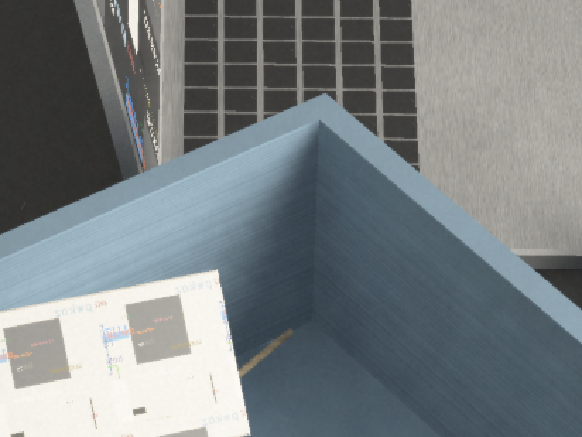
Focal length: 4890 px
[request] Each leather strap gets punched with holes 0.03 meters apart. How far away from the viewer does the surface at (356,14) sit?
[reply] The surface at (356,14) has a depth from the camera of 2.39 meters.
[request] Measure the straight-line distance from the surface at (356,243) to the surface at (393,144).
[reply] The straight-line distance between the surface at (356,243) and the surface at (393,144) is 0.15 meters.
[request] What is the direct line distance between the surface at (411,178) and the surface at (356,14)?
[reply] The surface at (411,178) and the surface at (356,14) are 0.28 meters apart.
